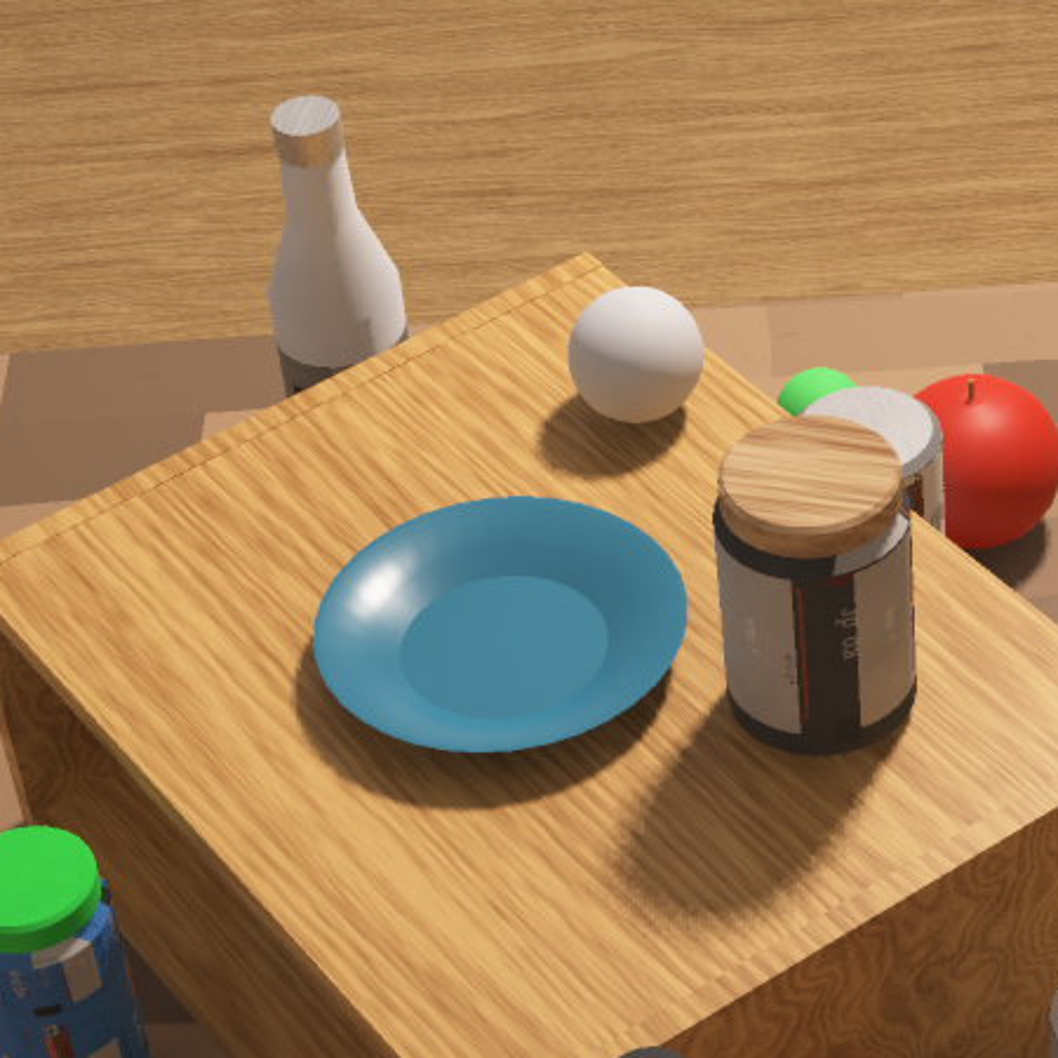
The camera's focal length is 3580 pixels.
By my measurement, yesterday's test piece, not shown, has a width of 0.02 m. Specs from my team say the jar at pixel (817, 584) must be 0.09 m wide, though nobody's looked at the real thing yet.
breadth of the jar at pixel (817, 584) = 0.07 m
